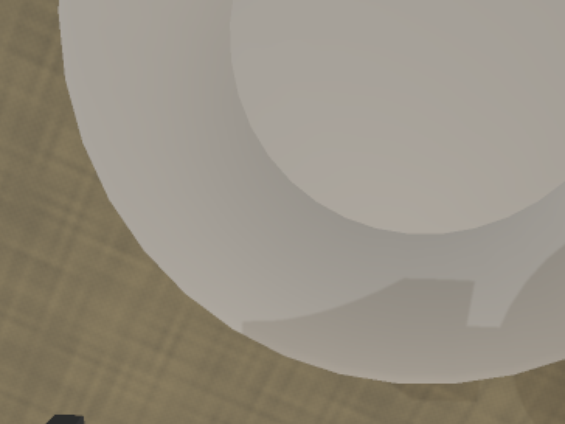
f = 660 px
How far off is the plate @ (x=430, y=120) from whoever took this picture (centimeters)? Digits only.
16.9

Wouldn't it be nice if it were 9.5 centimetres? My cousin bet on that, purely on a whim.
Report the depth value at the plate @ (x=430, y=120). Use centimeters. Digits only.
16.9

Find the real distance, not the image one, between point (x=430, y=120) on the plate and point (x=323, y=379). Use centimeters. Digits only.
8.2

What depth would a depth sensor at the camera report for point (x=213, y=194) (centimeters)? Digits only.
17

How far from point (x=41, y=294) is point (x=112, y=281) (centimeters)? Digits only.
2.1

